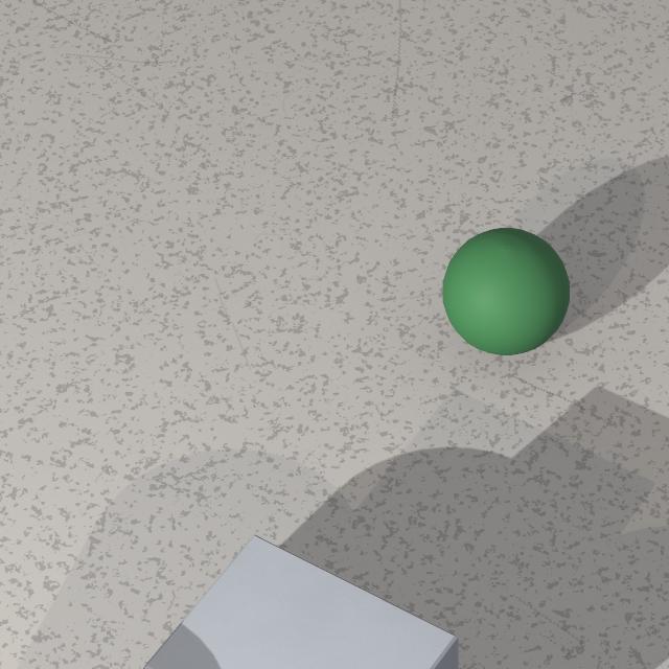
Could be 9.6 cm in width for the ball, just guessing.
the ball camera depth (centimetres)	86.6
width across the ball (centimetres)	4.2
